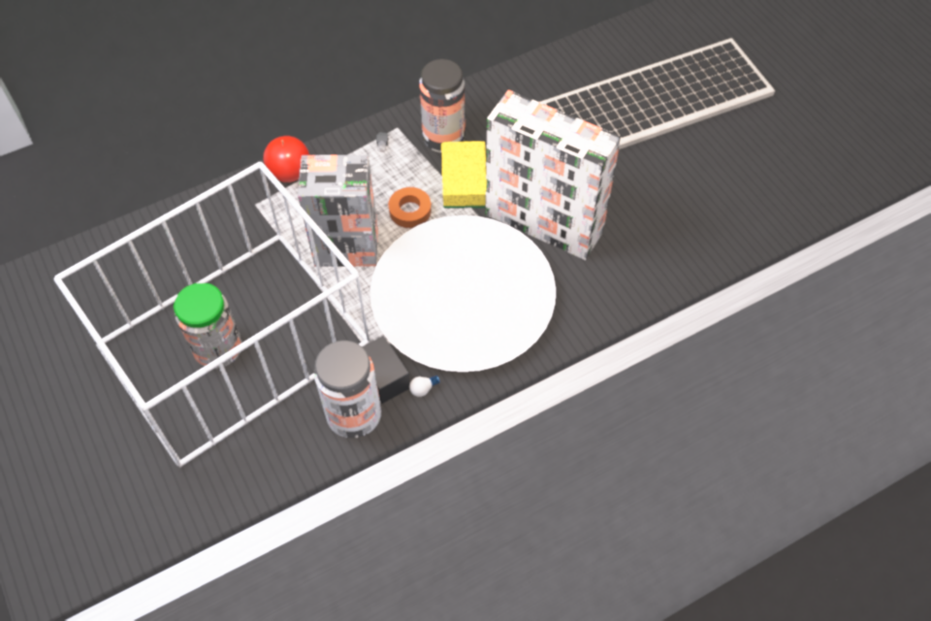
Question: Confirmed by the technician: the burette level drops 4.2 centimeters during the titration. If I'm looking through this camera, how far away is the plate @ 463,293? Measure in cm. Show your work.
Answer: True size ≈ 25.4 cm
Endpoints: (372, 287), (553, 300)
Size in the image = √((553 − 372)² + (300 − 287)²) = 181 px
Focal length ≈ 1000 px
Depth = focal length × true size / size in the image = 1000 × 25.4 / 181 = 140.3 cm
